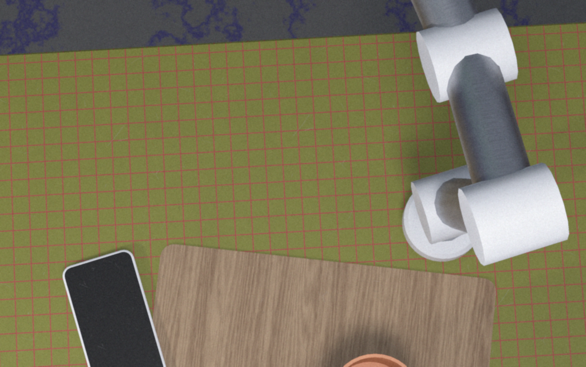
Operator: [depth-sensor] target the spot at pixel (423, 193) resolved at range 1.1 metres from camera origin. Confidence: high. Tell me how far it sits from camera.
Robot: 1.1 metres
